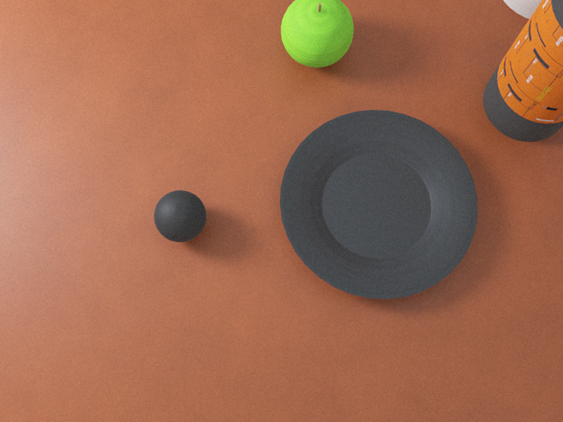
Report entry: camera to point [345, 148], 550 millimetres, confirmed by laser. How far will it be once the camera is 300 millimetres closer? 250 millimetres.
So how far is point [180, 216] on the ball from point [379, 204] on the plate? ~170 millimetres.
